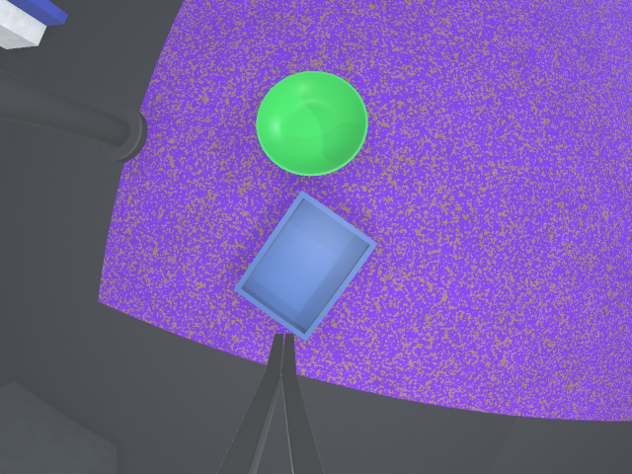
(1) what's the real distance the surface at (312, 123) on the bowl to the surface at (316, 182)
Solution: Approx. 8.3 centimetres.
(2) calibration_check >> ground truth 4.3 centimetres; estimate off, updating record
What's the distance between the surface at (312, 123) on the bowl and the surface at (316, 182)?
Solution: 4.3 centimetres.
